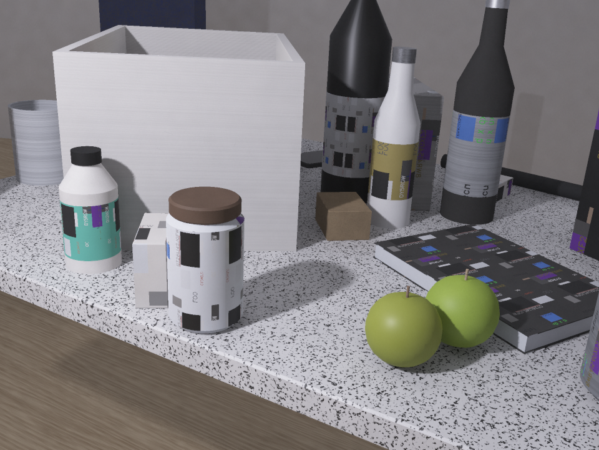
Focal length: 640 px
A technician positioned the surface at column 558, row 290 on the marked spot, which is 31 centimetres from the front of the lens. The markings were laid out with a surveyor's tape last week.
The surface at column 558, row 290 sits 31 centimetres from the camera.
